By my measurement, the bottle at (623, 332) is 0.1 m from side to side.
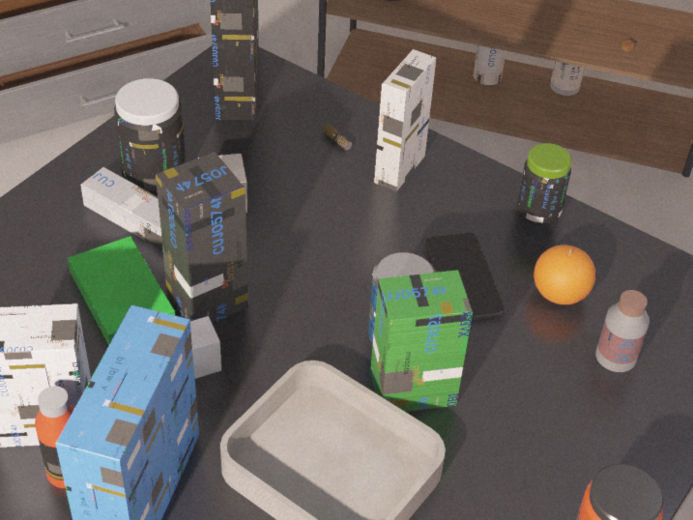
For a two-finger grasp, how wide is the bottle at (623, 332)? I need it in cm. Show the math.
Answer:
Real size = 10.0 cm (as stated)
So the width is 10.0 cm.
